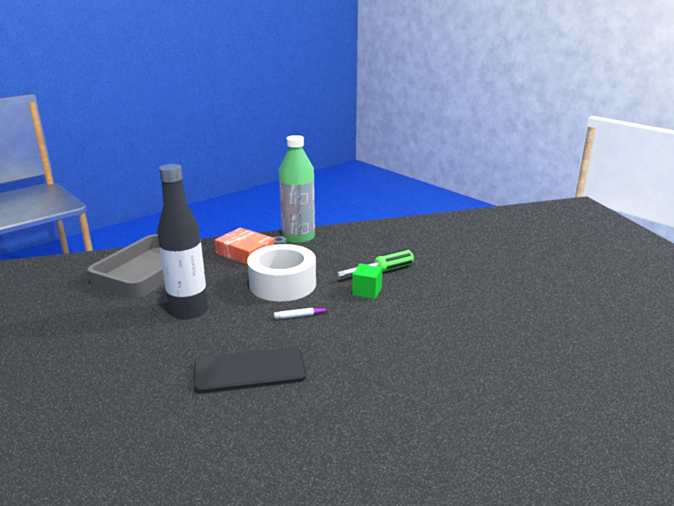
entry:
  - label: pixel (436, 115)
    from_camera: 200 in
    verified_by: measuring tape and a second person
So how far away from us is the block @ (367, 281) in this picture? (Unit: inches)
50.1 in from the camera.
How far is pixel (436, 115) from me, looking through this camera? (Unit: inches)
You said it's 200 in.
